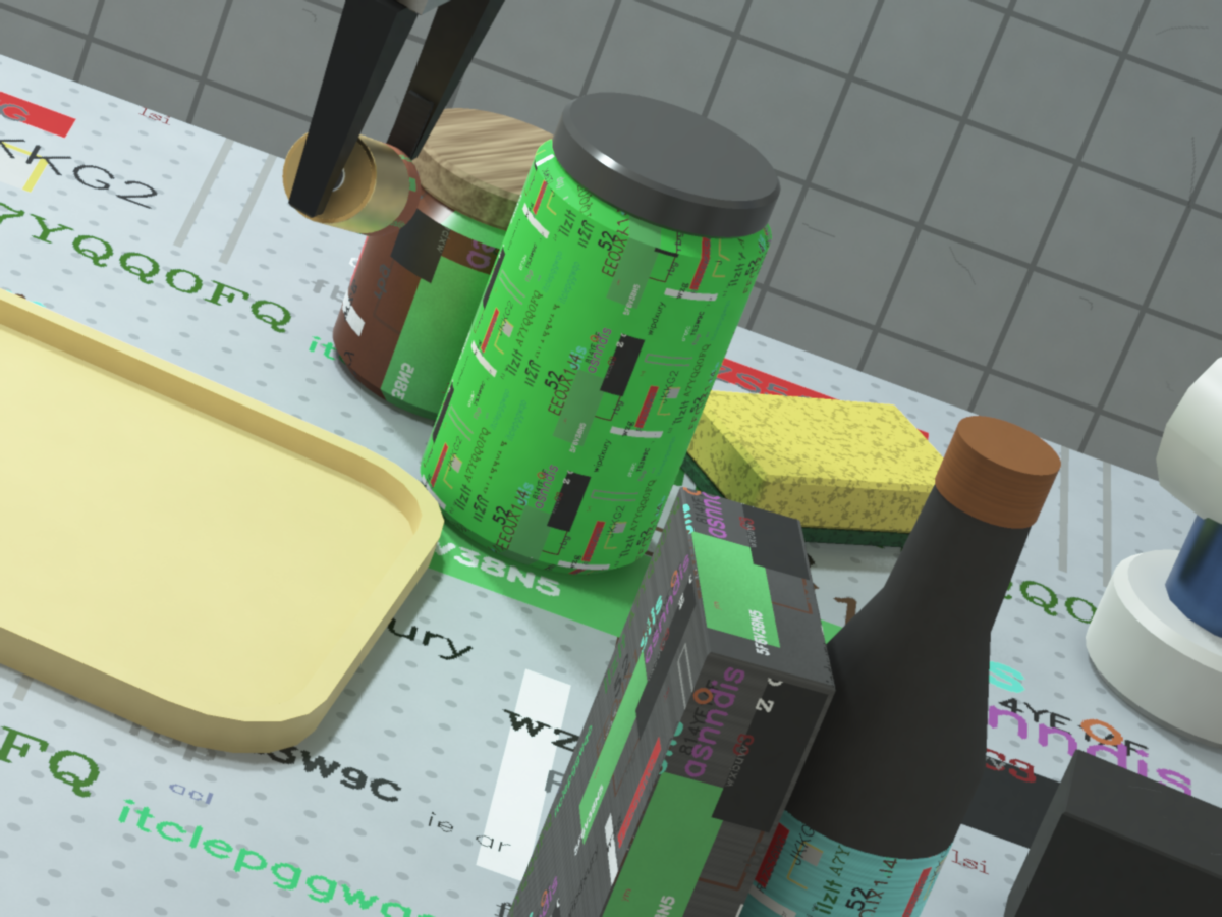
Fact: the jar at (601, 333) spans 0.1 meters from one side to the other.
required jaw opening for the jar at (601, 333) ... 0.1 meters
